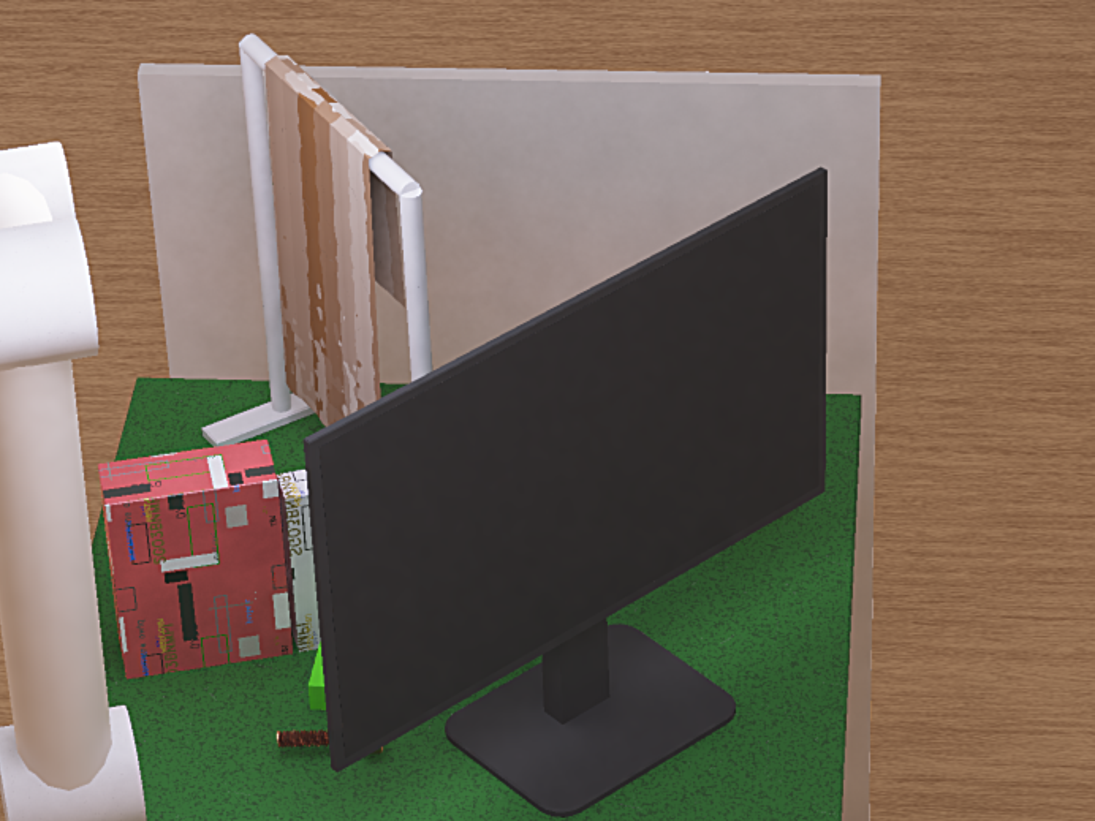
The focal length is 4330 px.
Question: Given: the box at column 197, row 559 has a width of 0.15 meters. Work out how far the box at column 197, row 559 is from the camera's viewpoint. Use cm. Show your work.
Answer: Actual size = 15.0 cm (your figure)
Opposite edges: (111, 571), (281, 547)
Size in pixels = sqrt((281 - 111)^2 + (571 - 547)^2) = 172 px
Distance = focal length * actual size / size in pixels = 4330 * 15.0 / 172 = 377.6 cm
